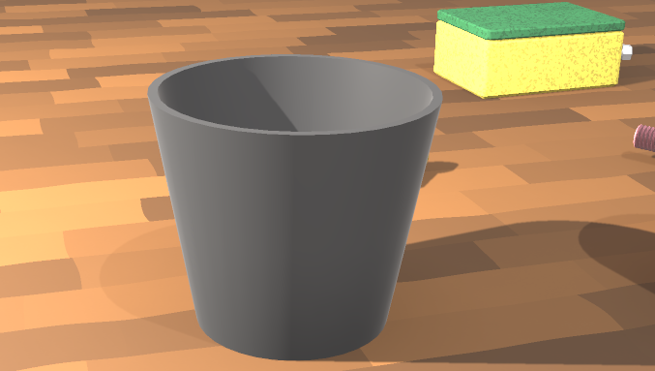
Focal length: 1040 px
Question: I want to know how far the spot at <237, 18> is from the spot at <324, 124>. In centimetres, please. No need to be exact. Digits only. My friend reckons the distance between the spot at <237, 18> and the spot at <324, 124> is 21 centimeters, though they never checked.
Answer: 44

